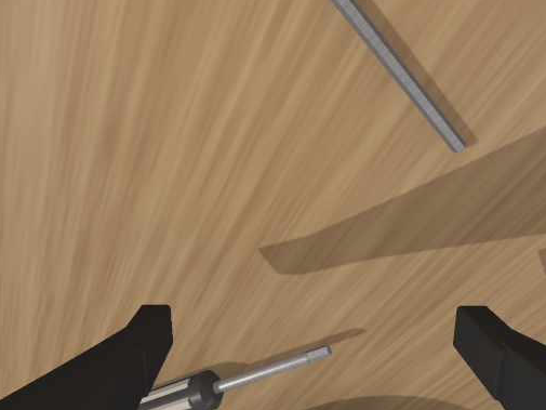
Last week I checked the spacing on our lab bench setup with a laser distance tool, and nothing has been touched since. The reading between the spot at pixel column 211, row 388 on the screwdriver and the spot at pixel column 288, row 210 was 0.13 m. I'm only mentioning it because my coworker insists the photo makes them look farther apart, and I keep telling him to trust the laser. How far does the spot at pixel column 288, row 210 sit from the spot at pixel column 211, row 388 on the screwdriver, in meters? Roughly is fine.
0.13 m
